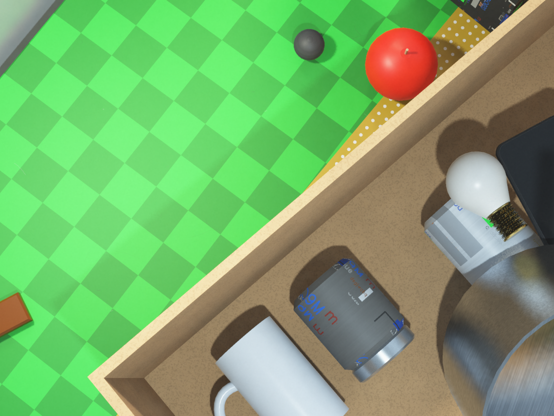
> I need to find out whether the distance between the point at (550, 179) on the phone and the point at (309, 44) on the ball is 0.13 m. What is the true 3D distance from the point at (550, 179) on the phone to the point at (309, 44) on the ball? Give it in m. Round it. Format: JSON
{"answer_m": 0.27}
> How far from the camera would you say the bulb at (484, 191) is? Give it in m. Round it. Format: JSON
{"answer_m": 0.82}
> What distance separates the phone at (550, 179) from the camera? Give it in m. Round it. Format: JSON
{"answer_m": 0.86}
